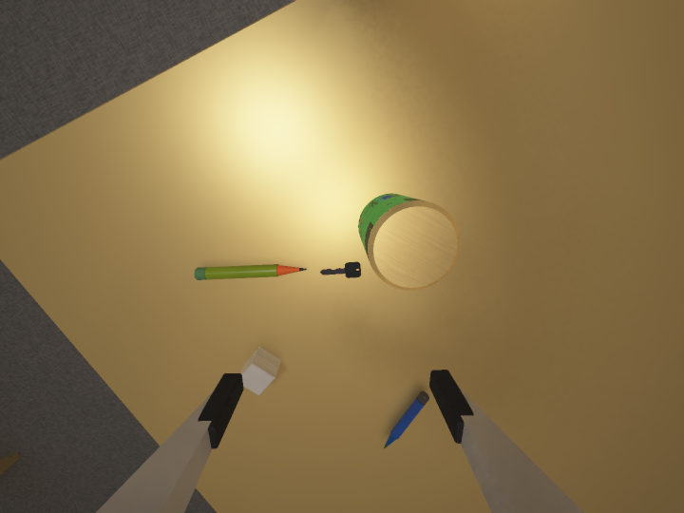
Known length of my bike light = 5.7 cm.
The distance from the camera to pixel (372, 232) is 20.3 cm.
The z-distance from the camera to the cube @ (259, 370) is 32.4 cm.
